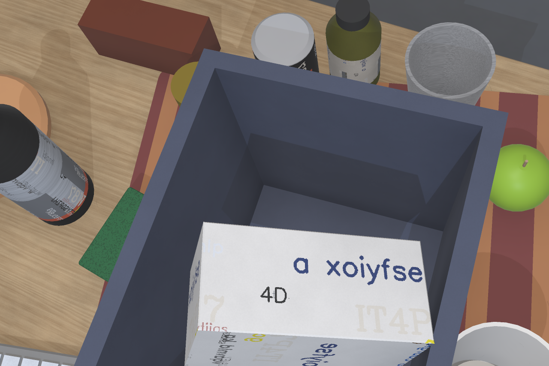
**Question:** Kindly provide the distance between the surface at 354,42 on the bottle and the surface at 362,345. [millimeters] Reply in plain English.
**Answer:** Straight-line distance, the surface at 354,42 on the bottle to the surface at 362,345: 313 millimetres.

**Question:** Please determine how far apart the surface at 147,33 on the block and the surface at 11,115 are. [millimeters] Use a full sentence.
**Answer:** The segment joining the surface at 147,33 on the block and the surface at 11,115 has a length of 178 millimetres.

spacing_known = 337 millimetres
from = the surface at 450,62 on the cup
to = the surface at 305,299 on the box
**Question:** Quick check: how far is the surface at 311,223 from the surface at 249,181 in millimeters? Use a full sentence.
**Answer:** The surface at 311,223 and the surface at 249,181 are 76 millimetres apart.

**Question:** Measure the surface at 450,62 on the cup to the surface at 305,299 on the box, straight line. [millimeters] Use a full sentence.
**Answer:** Going straight from the surface at 450,62 on the cup to the surface at 305,299 on the box covers 337 millimetres.

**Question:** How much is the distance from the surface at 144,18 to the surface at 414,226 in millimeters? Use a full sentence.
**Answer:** As the crow flies, the surface at 144,18 to the surface at 414,226 is 339 millimetres.

